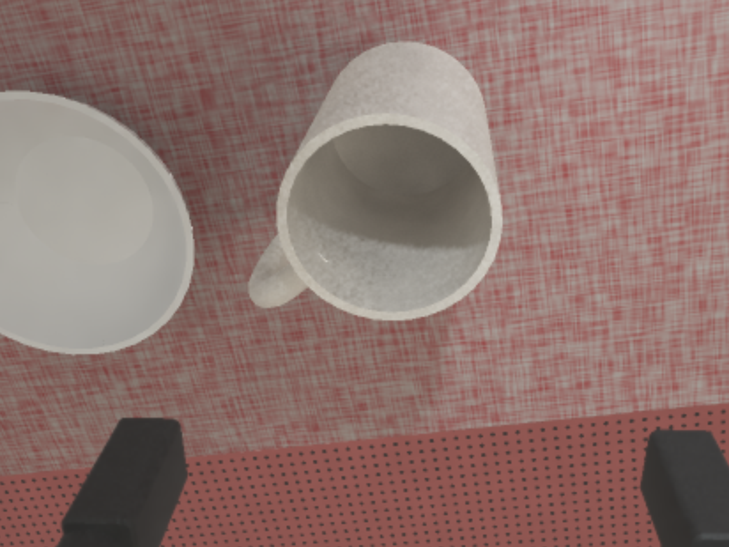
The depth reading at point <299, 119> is 311 millimeters.
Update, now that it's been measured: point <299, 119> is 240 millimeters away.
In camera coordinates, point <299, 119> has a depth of 240 millimeters.
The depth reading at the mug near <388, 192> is 245 millimeters.
